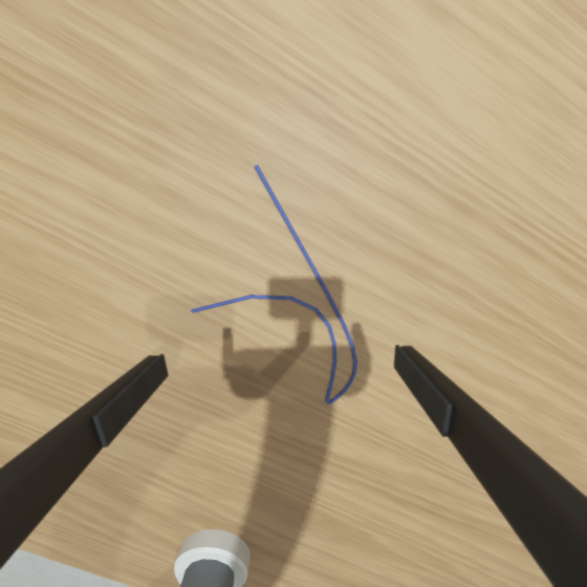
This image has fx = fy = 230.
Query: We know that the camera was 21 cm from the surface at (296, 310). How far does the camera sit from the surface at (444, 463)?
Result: 25.5 cm.
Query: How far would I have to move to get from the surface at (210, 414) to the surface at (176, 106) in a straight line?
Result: 27.2 cm.
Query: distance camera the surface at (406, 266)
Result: 19.8 cm.
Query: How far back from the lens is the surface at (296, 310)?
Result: 21 cm.
